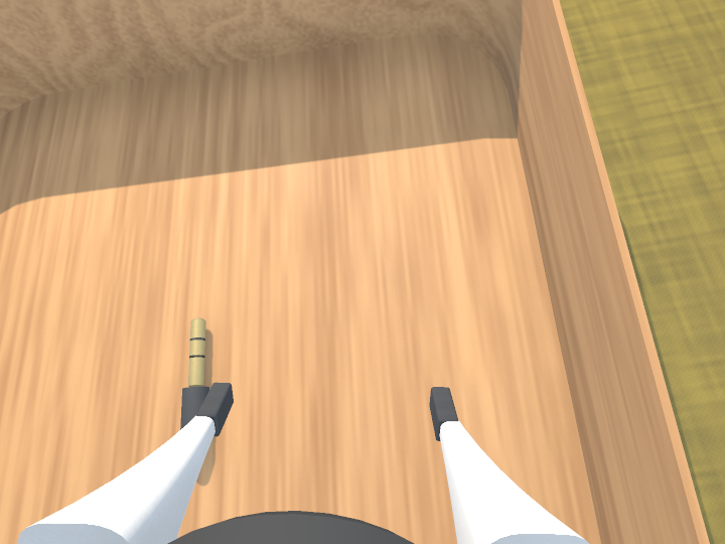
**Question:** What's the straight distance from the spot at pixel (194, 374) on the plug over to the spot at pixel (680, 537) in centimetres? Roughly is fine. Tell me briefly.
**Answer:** Looks like 17 cm.

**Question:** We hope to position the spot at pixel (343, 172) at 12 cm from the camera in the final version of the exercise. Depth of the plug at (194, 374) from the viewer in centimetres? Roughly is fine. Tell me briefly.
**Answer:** Roughly 18 cm from the viewpoint.

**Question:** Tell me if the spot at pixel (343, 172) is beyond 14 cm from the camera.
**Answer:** yes

